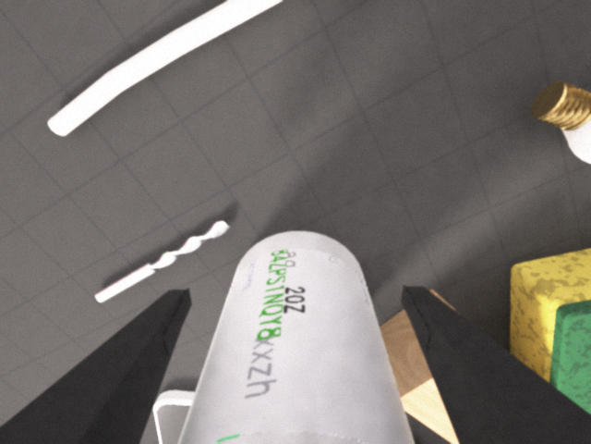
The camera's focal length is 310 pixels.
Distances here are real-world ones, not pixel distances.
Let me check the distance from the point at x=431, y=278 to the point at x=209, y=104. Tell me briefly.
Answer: Straight line: 119 mm.
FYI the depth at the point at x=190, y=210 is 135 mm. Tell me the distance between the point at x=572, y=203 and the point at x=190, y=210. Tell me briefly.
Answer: 161 mm
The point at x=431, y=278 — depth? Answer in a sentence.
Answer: It's 148 mm away.
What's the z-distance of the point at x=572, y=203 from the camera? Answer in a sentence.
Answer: It's 130 mm away.
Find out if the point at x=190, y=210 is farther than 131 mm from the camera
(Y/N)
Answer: Y
